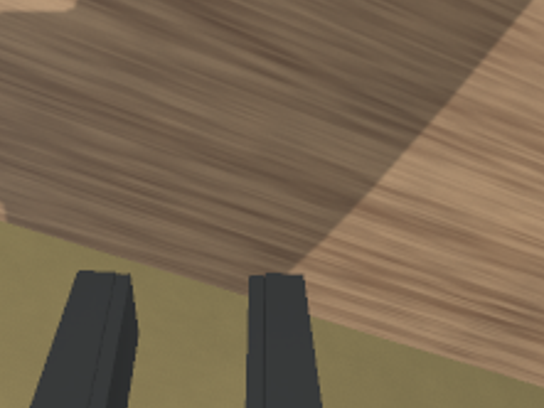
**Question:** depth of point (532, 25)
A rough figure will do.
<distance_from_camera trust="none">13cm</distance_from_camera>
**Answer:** 27cm

